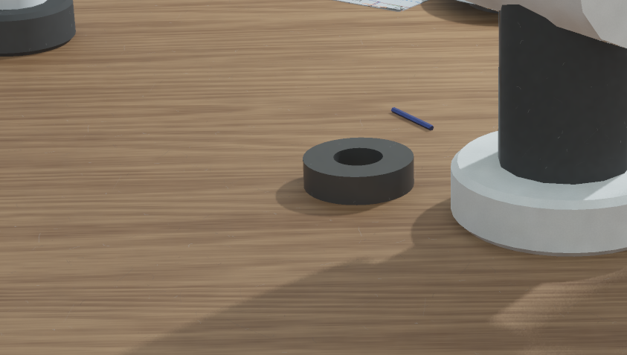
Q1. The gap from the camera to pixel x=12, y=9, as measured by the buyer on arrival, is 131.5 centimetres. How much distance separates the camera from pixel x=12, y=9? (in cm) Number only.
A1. 131.5

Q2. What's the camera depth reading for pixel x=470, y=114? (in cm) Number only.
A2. 115.2

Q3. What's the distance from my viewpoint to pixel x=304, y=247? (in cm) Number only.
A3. 95.3

